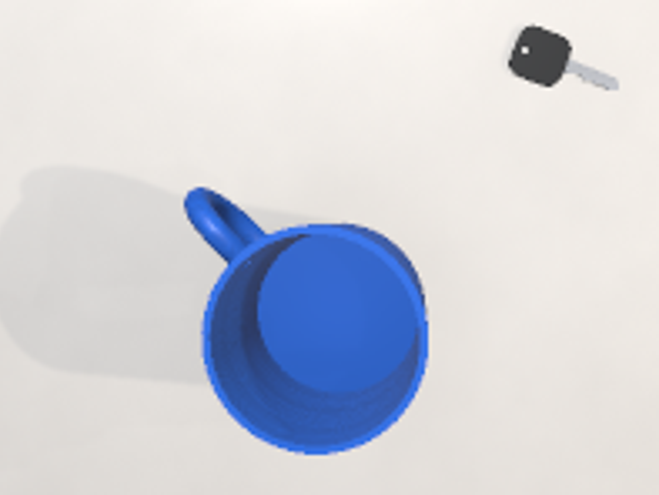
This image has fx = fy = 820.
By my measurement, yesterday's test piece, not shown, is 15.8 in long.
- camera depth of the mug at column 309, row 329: 14.8 in
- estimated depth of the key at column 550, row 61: 14.3 in
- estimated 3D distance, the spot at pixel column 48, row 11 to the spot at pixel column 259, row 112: 4.9 in
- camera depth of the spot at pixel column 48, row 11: 15.3 in
